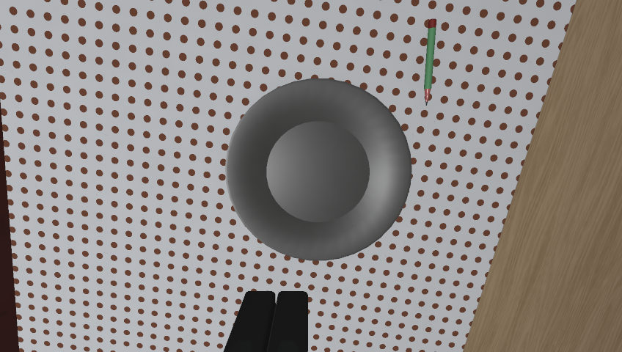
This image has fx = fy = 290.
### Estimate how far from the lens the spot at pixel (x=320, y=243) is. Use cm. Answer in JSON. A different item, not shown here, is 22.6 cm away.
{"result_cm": 39.3}

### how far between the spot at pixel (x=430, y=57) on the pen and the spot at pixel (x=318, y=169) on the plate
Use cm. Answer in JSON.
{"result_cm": 19.2}

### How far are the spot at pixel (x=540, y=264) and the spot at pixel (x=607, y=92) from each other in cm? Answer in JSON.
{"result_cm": 66.1}

